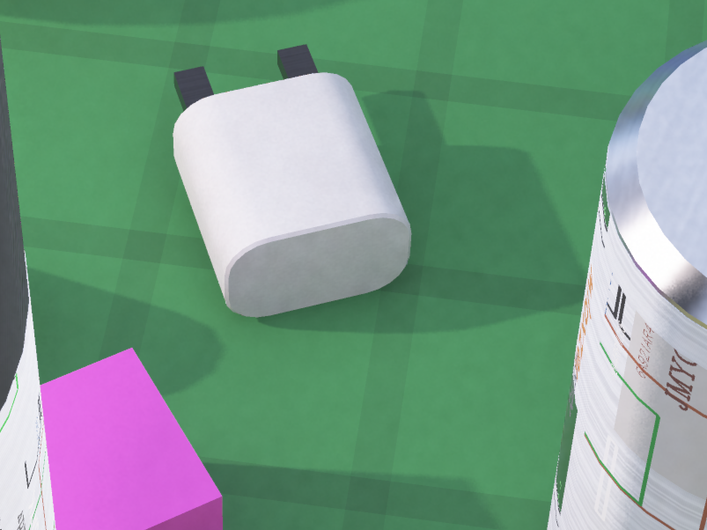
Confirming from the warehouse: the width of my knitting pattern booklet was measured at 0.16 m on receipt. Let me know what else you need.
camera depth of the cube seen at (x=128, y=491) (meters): 0.454
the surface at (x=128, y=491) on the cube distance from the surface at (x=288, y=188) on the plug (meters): 0.082
